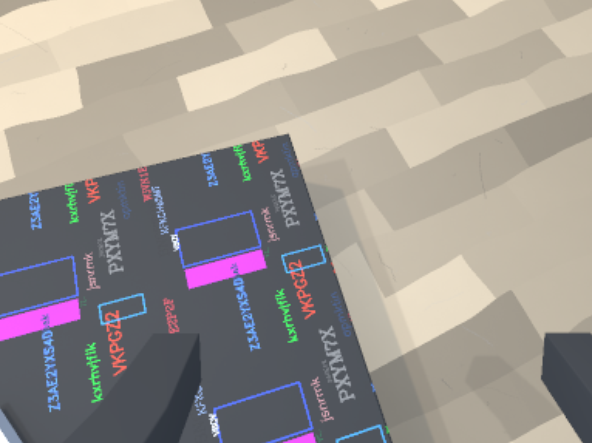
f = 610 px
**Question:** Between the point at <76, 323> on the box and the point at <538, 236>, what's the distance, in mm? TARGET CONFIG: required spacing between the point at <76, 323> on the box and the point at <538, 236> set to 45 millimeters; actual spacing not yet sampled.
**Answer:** 213 millimeters

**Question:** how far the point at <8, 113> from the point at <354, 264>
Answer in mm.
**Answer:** 196 millimeters

